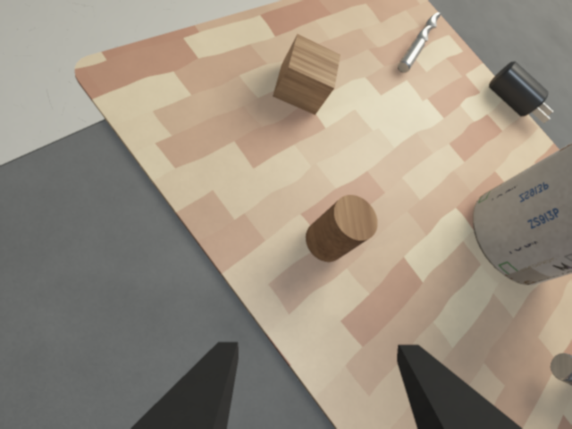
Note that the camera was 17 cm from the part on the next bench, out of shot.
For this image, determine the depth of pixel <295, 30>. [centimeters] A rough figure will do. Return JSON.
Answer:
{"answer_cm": 32}
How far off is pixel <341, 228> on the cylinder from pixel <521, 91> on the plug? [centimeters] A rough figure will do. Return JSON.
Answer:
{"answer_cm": 26}
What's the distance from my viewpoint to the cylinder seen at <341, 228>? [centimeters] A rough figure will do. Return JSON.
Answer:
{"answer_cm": 22}
